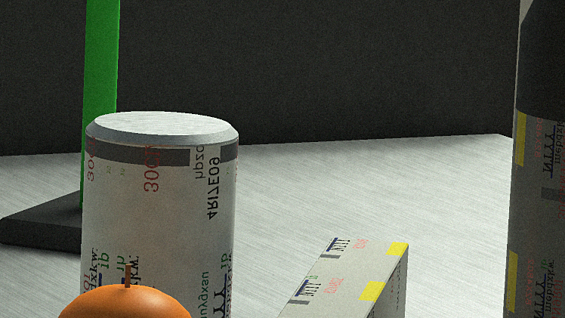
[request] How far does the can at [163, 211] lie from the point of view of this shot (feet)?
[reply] That's 5 ft.
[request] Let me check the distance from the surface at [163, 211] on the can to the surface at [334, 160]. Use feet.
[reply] They're about 1.9 ft apart.
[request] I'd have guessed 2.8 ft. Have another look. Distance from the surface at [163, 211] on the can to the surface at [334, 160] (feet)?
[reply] Straight line: 1.9 ft.
